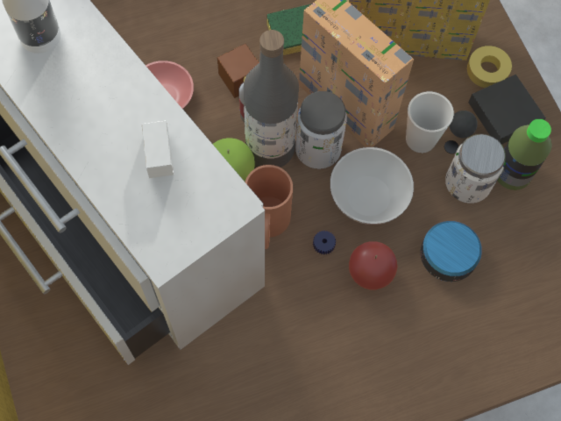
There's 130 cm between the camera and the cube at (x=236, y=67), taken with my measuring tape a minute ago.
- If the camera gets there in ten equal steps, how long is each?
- 13 cm
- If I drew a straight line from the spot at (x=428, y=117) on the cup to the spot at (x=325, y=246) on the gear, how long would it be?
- 24 cm
